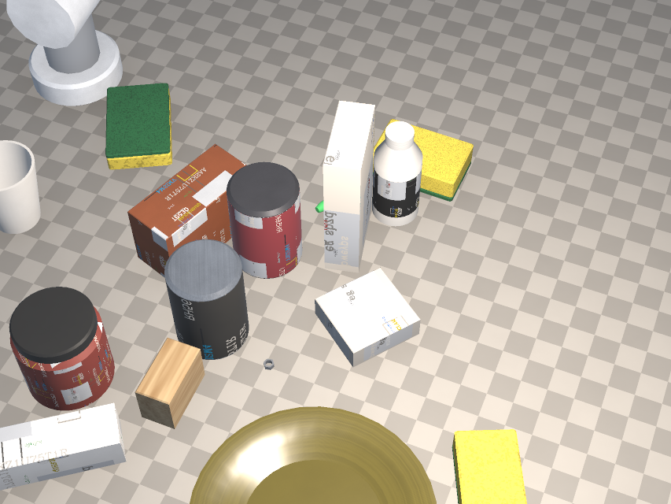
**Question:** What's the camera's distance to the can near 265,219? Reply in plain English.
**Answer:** I'd say 1.102 m.

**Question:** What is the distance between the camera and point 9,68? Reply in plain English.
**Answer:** I'd estimate 1.386 m.

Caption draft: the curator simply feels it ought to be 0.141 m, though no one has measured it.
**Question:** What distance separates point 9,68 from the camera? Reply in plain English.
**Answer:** 1.386 m from the camera.

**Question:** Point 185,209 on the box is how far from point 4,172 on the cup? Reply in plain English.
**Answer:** Approximately 0.228 m.

